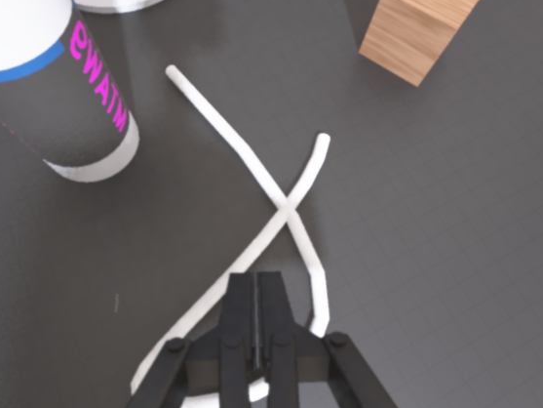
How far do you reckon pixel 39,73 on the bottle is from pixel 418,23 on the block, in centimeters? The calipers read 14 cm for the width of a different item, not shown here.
Measured in 3D, the distance from pixel 39,73 on the bottle to pixel 418,23 on the block is 16.2 cm.
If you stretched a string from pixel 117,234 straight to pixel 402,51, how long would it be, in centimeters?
The Euclidean distance from pixel 117,234 to pixel 402,51 measures 16.9 cm.
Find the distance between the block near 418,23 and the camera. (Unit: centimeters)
Along the camera's viewing axis, the block near 418,23 is 17.2 cm out.
